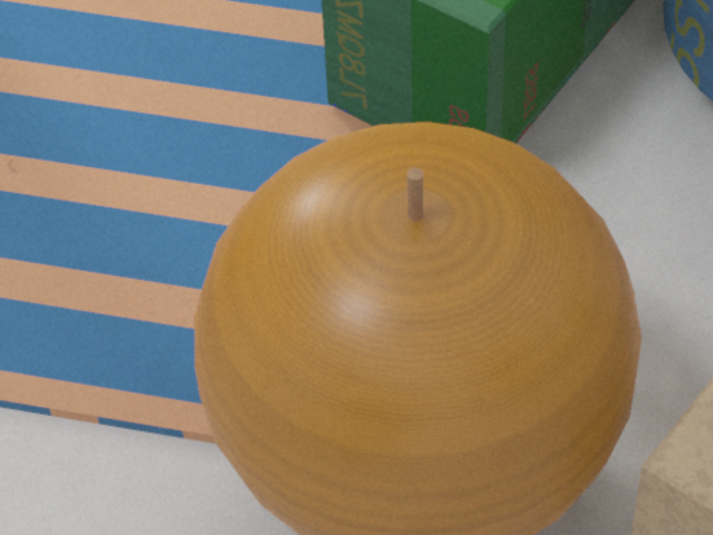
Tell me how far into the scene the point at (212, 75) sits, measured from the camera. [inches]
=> roughly 17in
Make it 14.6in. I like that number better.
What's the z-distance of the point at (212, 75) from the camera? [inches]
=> roughly 17in
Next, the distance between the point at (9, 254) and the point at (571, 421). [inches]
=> roughly 5.4in
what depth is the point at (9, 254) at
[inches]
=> roughly 15.9in
